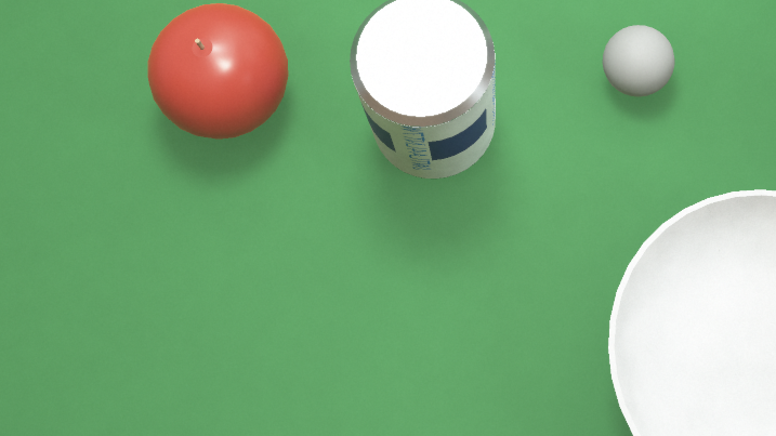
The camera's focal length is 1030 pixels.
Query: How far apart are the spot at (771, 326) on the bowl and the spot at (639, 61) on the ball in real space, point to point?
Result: 0.167 metres
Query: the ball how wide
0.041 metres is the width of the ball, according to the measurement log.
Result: 0.041 metres
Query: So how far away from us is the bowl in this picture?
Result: 0.586 metres
